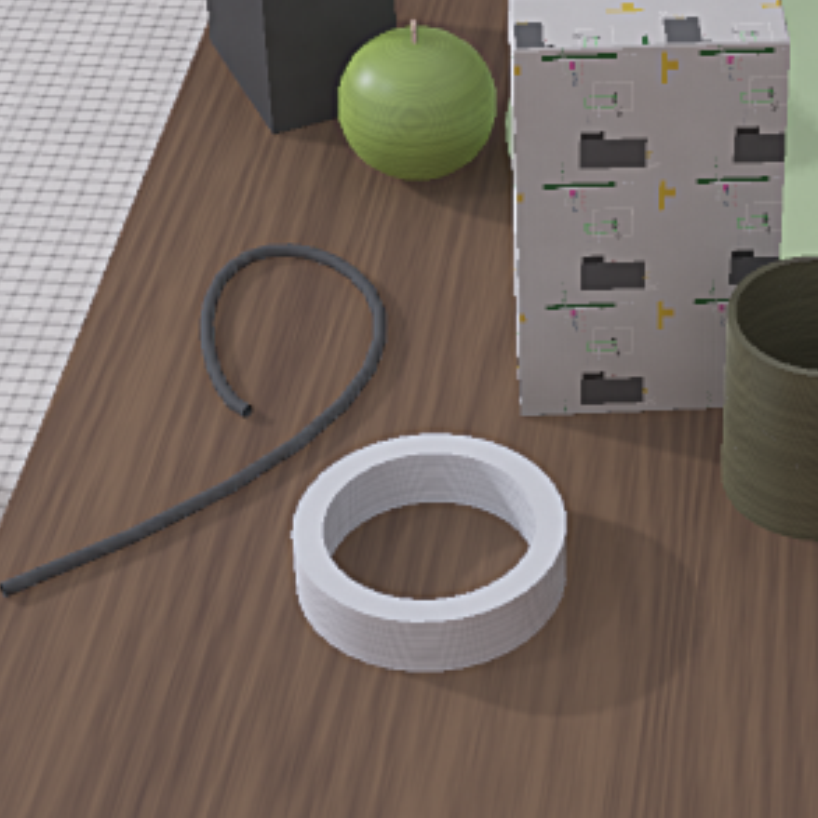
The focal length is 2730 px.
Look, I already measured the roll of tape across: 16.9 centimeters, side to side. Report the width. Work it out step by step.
Physical size = 16.9 cm (from the question)
No estimate is needed, so the answer is 16.9 cm.
